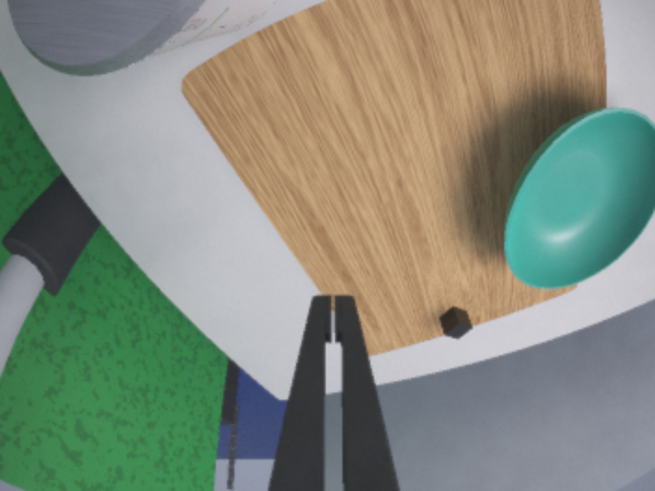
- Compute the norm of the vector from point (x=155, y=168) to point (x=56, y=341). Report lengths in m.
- 0.226 m
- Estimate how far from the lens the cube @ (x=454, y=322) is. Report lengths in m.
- 0.302 m
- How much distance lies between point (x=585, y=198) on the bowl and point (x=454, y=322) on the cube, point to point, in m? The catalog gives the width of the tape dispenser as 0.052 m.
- 0.179 m
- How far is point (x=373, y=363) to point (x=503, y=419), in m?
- 0.366 m
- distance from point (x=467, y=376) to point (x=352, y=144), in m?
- 0.599 m
